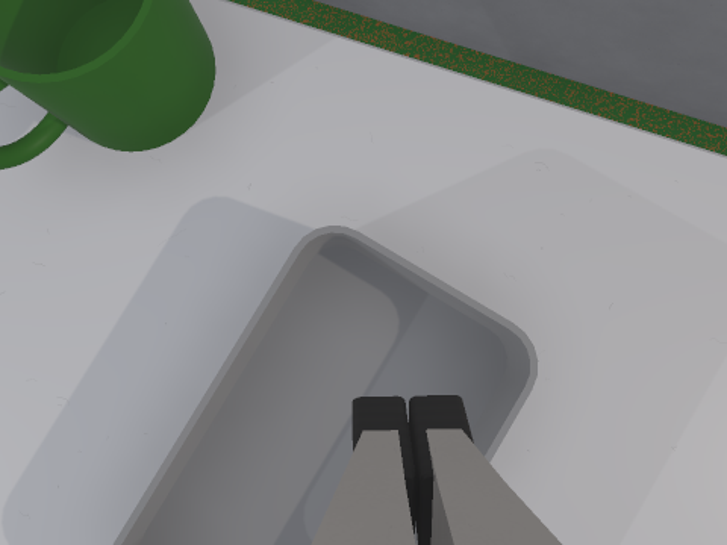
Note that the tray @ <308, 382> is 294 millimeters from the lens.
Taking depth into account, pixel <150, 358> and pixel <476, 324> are 151 millimeters apart.
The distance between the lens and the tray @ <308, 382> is 294 millimeters.
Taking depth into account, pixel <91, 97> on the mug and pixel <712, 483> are 306 millimeters apart.
